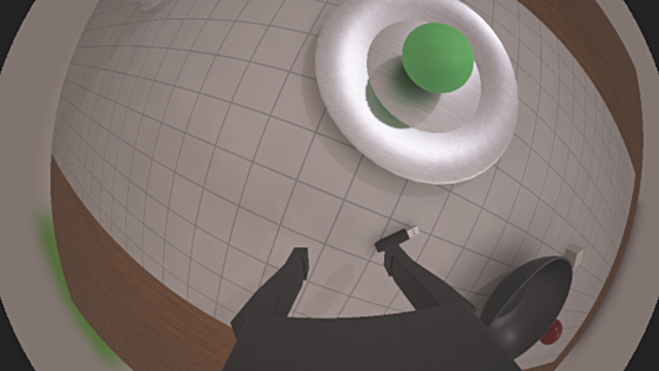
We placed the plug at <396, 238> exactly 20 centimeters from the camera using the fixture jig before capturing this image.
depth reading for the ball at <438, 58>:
13 centimeters
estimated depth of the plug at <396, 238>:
20 centimeters
